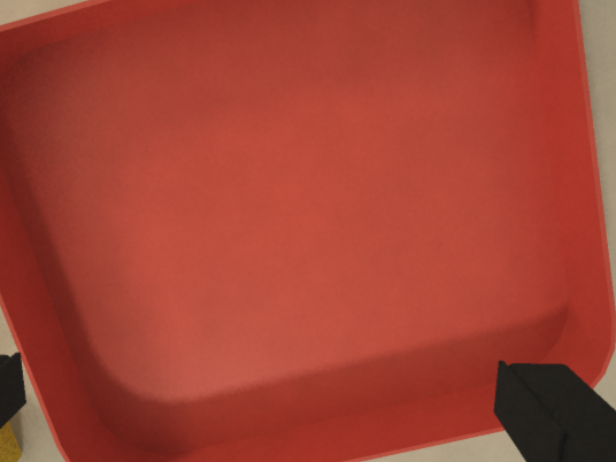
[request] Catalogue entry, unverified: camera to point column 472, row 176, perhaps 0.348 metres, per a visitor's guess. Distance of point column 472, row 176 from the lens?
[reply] 0.282 metres
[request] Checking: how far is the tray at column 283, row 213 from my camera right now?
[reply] 0.283 metres
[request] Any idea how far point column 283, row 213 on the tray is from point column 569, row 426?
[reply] 0.207 metres
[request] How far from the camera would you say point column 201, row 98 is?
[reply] 0.269 metres
